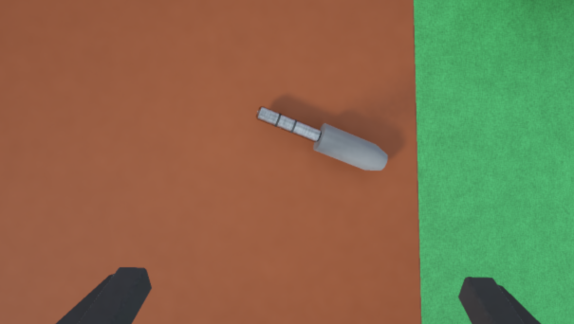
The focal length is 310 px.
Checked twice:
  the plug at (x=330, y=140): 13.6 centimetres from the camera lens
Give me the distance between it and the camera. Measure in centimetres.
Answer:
Depth: 13.6 centimetres.
